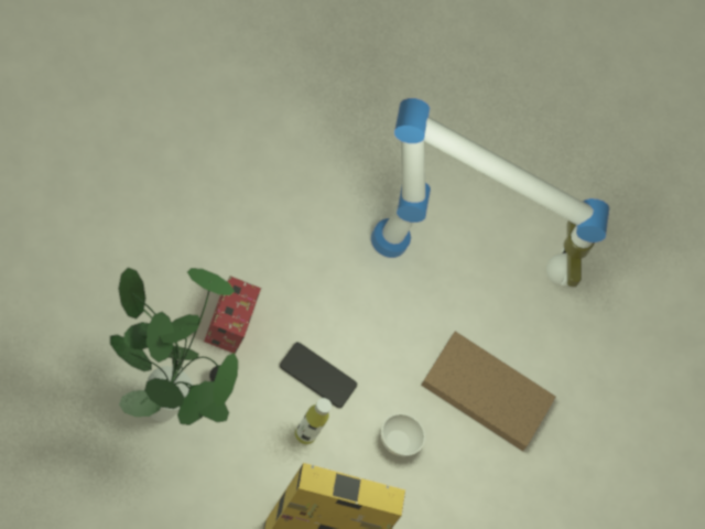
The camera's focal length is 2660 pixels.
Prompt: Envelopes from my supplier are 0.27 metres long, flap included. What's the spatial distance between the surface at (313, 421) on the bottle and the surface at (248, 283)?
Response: ~0.33 metres

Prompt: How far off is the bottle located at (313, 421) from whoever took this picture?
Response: ~5.22 metres

